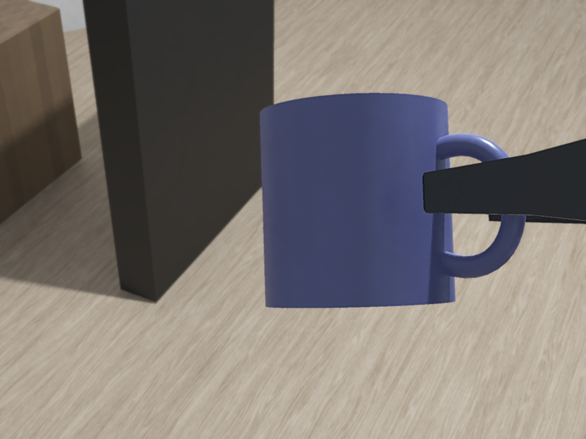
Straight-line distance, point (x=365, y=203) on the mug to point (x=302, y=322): 48.8 inches.
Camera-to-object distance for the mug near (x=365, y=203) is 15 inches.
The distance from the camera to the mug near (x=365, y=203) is 15 inches.
